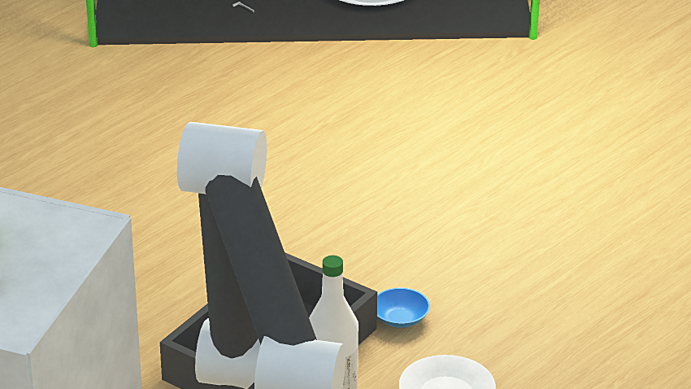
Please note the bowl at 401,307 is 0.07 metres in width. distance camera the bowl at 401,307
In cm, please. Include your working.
Physical span = 7.0 cm (your figure)
Edge pixels: (377, 307), (429, 307)
Span in pixels = 429 − 377 = 52 px
Focal length ≈ 2310 px
Depth = focal length × physical span / span in pixels = 2310 × 7.0 / 52 = 311.0 cm
